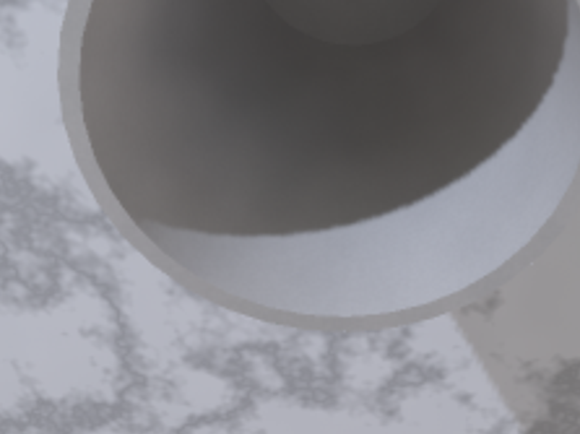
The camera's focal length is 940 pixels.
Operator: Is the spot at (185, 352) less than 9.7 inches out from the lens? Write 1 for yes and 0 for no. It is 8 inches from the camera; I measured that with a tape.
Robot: 1
